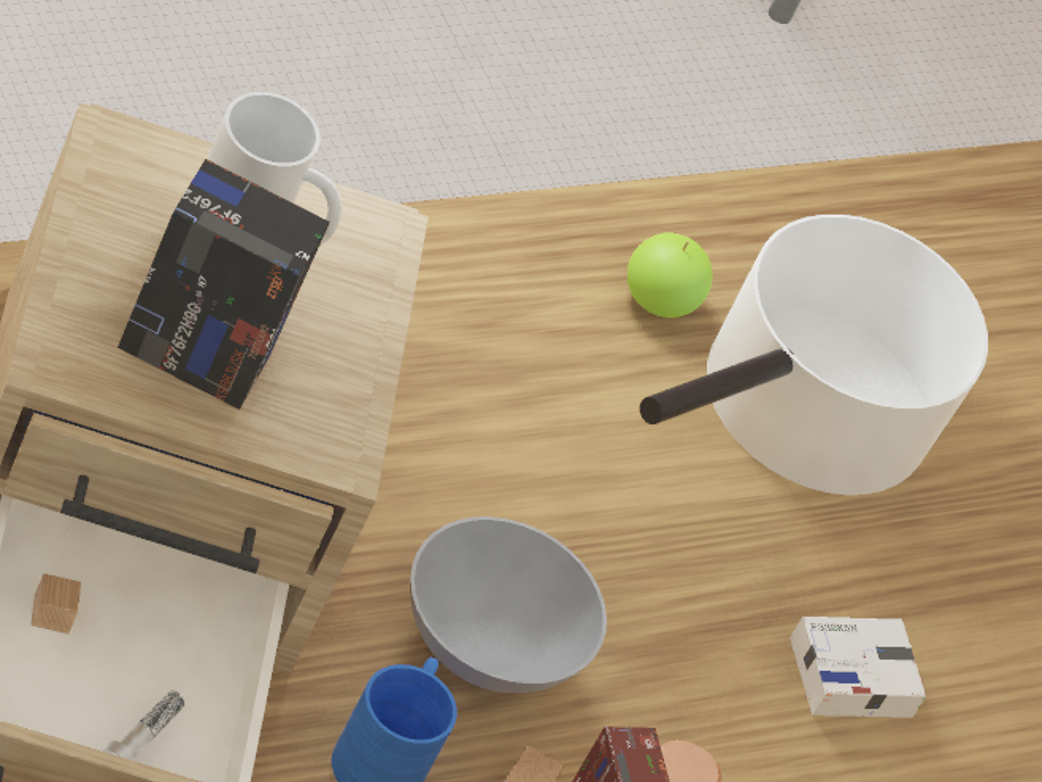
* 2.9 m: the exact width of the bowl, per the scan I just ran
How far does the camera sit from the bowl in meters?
around 3.56 m
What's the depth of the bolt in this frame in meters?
around 3.33 m
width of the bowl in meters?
It looks closer to 0.15 m, so I'd double-check that 2.9 m.
